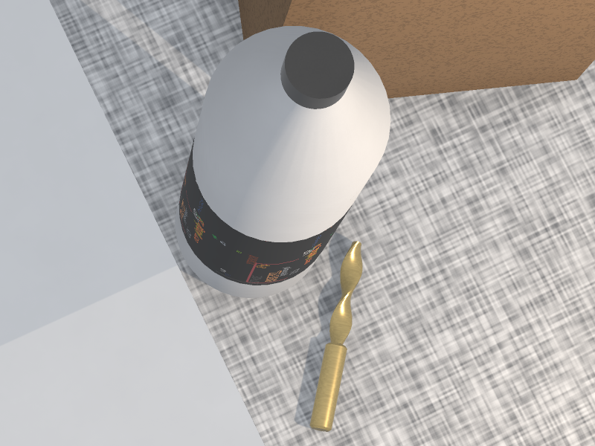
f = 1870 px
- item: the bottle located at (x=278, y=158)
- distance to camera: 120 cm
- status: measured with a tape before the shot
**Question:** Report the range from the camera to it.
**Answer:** 120 cm

